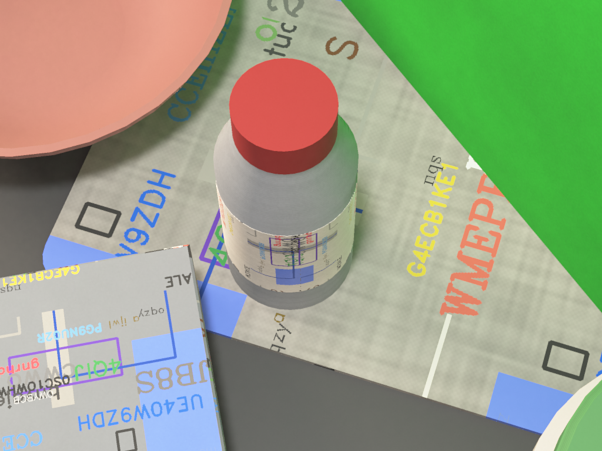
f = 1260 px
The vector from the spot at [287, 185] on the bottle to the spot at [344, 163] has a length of 19 mm.
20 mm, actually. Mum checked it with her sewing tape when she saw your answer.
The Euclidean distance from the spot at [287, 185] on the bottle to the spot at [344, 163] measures 20 mm.
